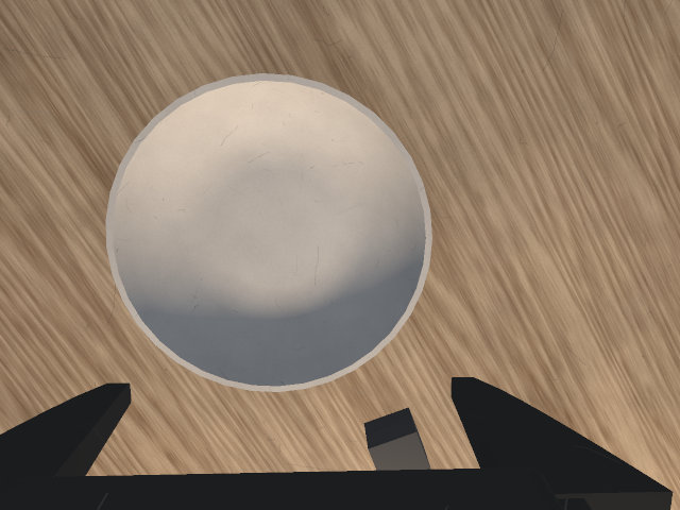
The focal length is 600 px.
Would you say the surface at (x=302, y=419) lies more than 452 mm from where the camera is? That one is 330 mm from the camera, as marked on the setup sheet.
Nope.
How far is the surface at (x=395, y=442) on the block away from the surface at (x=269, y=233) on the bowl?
The surface at (x=395, y=442) on the block and the surface at (x=269, y=233) on the bowl are 124 mm apart.
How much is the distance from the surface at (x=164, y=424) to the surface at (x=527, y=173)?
The Euclidean distance from the surface at (x=164, y=424) to the surface at (x=527, y=173) measures 234 mm.
